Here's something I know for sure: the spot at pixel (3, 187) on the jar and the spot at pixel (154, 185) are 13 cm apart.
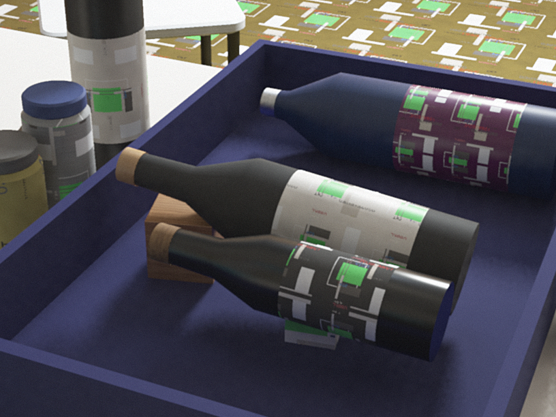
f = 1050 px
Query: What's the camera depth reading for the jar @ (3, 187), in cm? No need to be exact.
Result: 90
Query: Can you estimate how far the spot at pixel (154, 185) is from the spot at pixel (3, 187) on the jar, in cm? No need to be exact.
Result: 13
